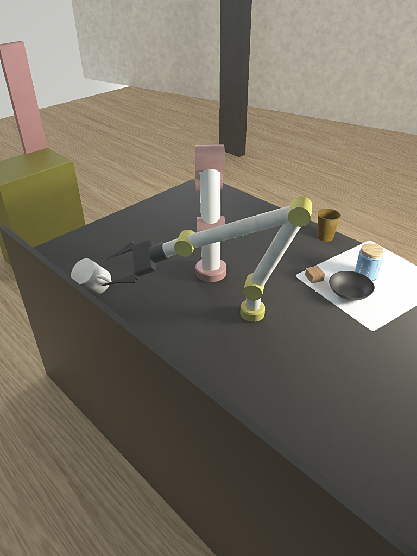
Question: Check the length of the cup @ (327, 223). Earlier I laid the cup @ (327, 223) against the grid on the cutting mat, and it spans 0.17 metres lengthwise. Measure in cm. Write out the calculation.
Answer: True size = 17.0 cm, as given
No estimate is needed, so the answer is 17.0 cm.
